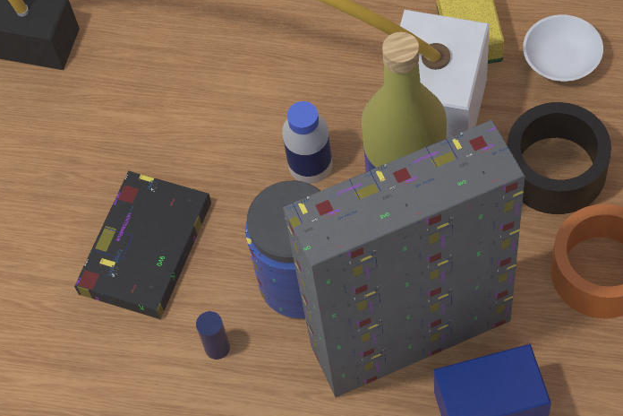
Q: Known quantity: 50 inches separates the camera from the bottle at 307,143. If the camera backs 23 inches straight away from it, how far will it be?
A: 73 inches
